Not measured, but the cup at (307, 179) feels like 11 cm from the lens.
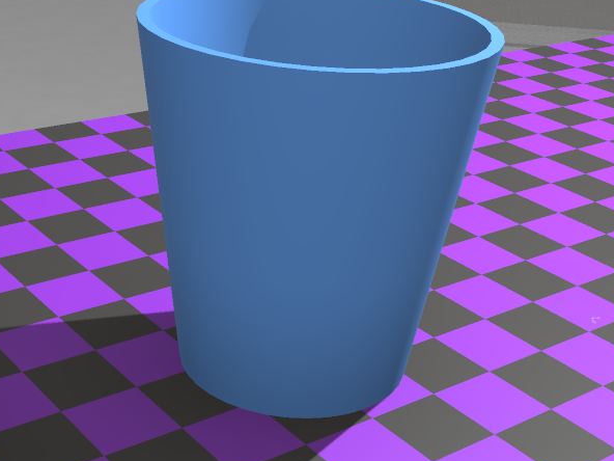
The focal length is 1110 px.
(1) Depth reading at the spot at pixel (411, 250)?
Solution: 25.8 cm.
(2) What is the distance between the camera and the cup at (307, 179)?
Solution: 23.7 cm.
